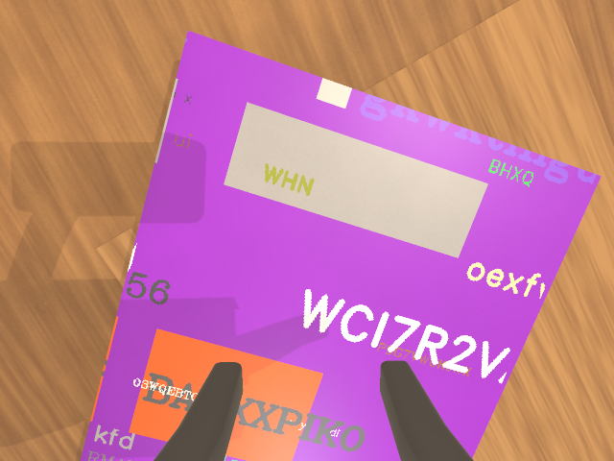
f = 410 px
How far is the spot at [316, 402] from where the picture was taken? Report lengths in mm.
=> 156 mm.
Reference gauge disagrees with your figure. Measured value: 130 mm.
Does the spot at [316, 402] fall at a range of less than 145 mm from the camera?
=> Yes.
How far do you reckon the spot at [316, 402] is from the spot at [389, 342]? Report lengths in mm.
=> 30 mm.
